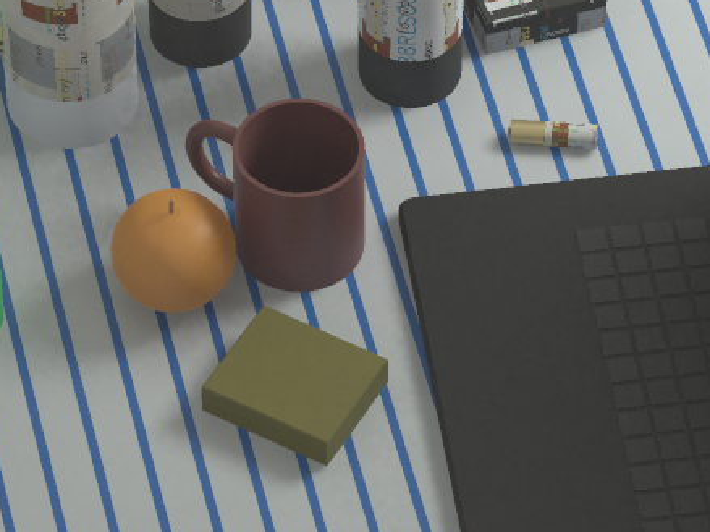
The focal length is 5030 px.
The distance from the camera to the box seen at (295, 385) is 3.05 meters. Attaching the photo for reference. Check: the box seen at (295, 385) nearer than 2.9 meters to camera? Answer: No.
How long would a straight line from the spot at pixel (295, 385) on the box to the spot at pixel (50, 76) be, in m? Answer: 0.27 meters.
